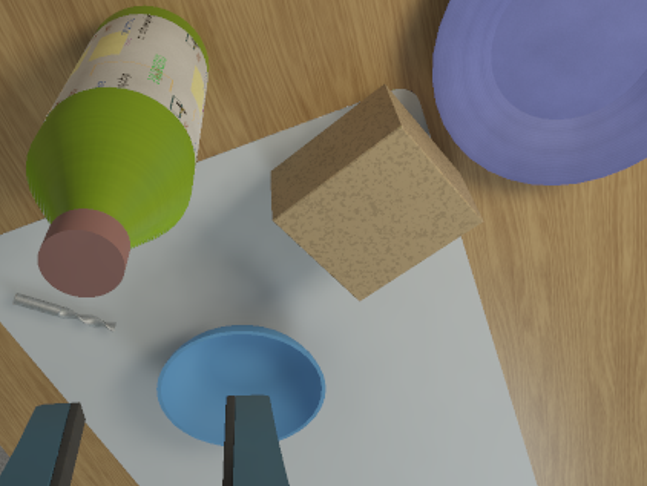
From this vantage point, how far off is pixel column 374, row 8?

The depth is 0.378 m.

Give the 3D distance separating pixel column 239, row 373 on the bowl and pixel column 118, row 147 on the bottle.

I'd say 0.309 m.

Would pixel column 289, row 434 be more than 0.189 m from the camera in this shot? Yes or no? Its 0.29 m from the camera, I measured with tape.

Yes

